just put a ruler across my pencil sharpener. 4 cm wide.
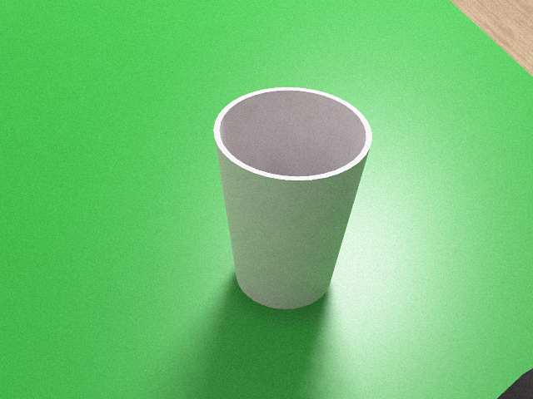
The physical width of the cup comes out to 7.1 cm.
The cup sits 40.7 cm from the camera.
